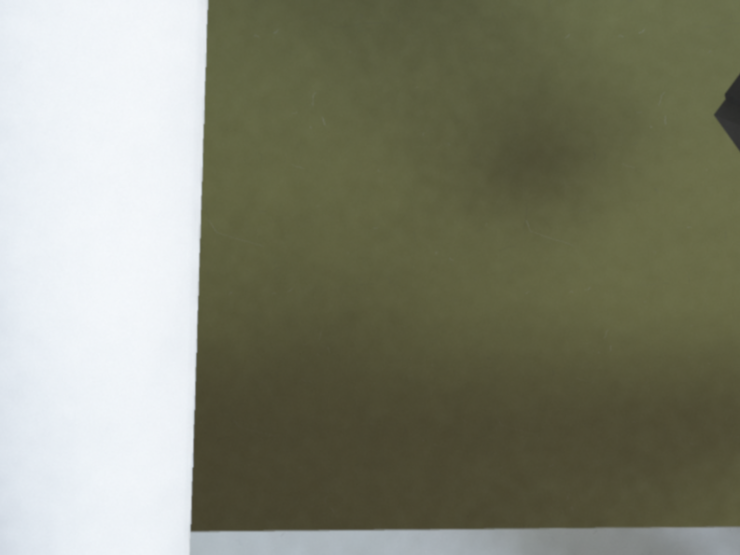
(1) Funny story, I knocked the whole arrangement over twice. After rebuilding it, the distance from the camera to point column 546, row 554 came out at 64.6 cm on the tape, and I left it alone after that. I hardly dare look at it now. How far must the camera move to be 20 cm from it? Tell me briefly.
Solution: Going by the figure you gave, it's 44.6 cm.
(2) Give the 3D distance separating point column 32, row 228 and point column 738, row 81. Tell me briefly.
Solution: Straight line: 37.5 cm.
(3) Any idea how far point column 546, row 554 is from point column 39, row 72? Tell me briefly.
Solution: Straight line: 50.6 cm.
